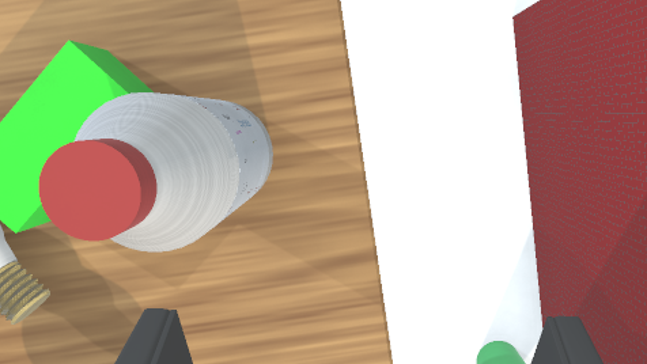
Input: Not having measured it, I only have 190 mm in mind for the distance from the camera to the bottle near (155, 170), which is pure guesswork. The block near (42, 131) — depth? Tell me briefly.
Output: I'd estimate 277 mm.
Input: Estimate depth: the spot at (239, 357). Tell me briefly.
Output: Approximately 331 mm.
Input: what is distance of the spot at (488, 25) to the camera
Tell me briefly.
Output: Close to 1004 mm.
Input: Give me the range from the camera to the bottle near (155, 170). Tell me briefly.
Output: Roughly 178 mm from the viewpoint.
